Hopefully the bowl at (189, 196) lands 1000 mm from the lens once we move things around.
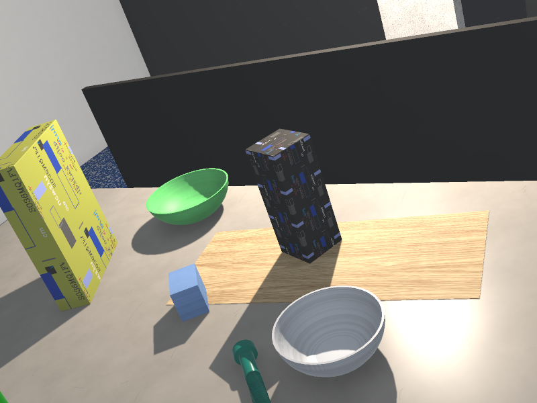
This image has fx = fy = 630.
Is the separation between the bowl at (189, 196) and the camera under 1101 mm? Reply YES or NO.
NO.
